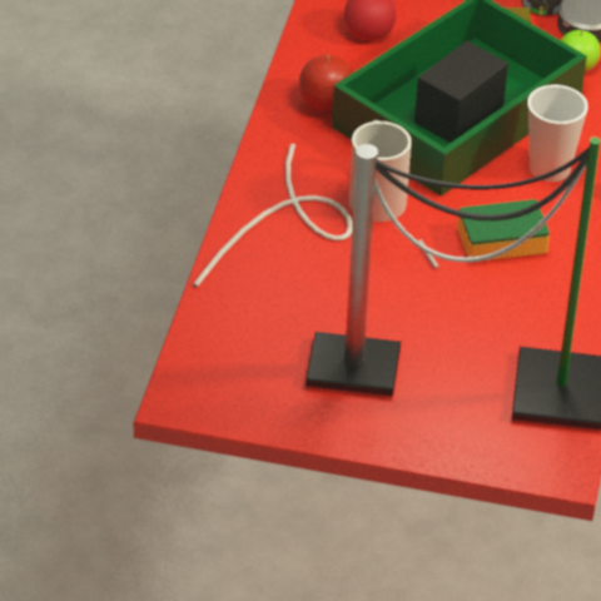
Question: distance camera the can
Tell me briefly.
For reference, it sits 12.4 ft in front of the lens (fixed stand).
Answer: It's 12.4 ft.

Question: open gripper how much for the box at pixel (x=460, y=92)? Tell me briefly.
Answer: 0.3 ft wide.

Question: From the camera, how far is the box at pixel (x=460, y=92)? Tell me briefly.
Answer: The camera is 11.7 ft from the box at pixel (x=460, y=92).

